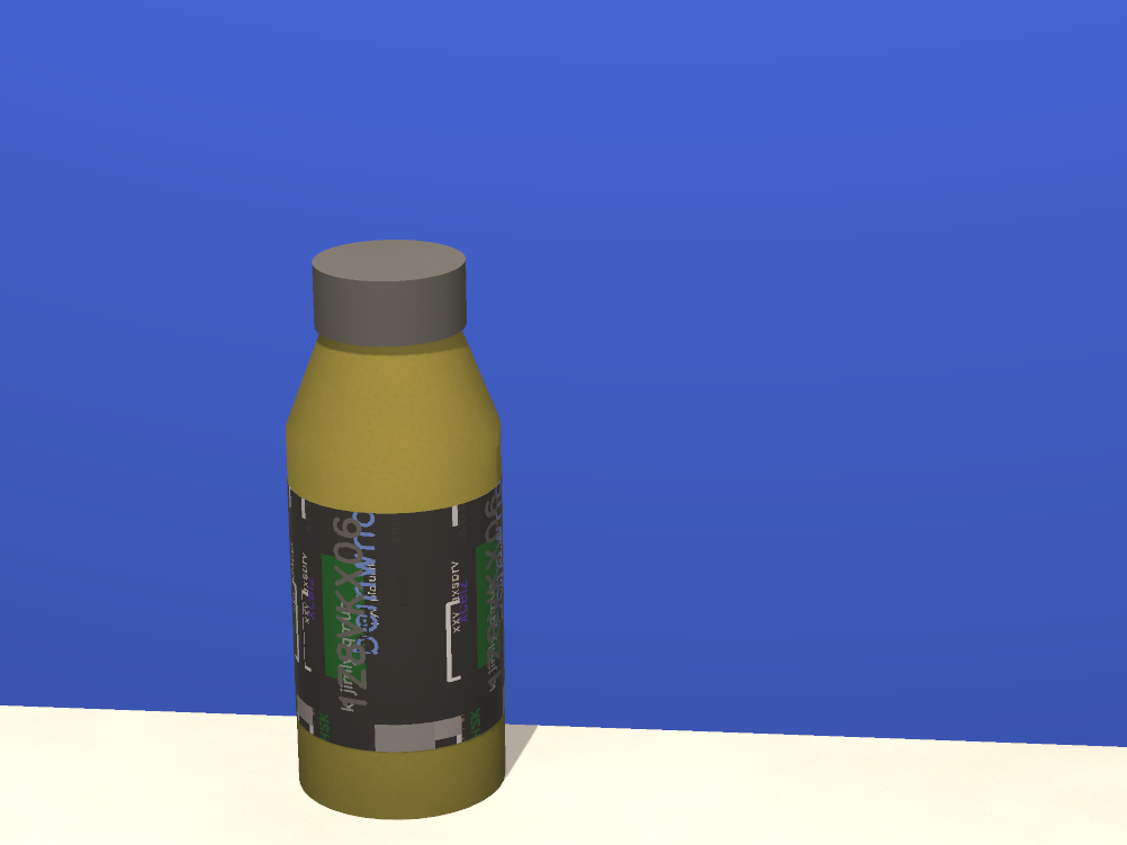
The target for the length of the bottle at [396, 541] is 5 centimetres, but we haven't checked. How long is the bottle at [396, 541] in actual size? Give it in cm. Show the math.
Depth ≈ 59.0 cm
Edge pixels: (388, 239), (402, 819)
Span in pixels = √((402 − 388)² + (819 − 239)²) = 580 px
Focal length ≈ 2960 px
Physical span = depth × span in pixels ÷ focal length = 59.0 × 580 ÷ 2960 = 11.6 cm
